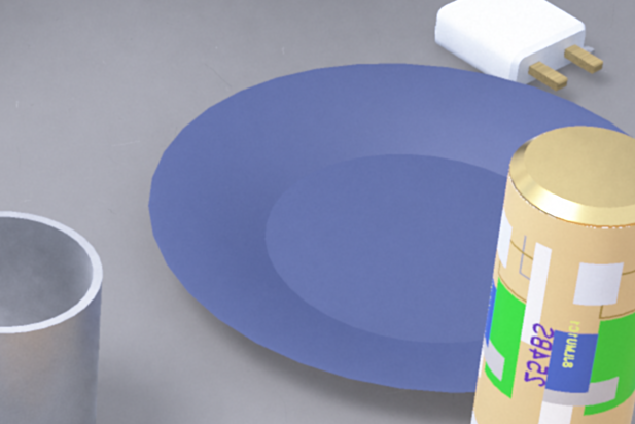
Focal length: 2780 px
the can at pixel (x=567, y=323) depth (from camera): 88.8 cm
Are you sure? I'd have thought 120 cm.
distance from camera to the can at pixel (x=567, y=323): 88.8 cm
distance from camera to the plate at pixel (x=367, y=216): 107.4 cm
